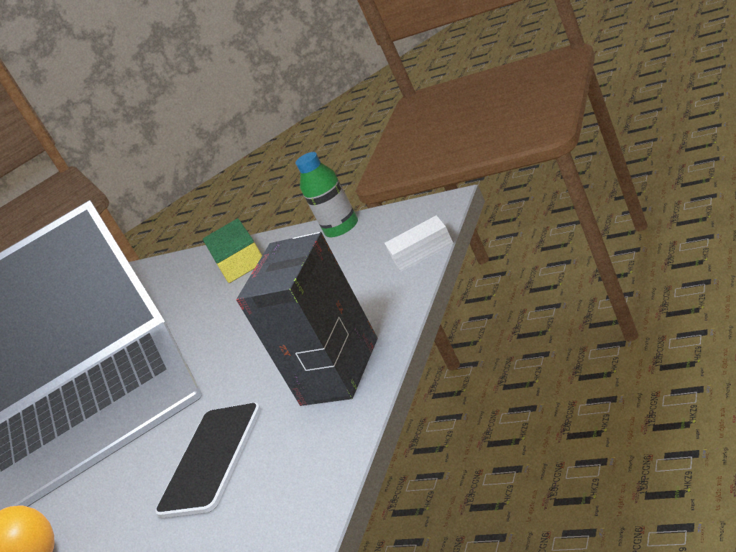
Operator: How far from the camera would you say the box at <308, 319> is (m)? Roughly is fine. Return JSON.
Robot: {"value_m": 1.04}
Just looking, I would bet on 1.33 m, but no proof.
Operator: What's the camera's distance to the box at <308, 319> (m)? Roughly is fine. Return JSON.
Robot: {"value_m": 1.04}
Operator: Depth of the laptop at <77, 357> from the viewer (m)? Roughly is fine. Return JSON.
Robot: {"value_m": 1.37}
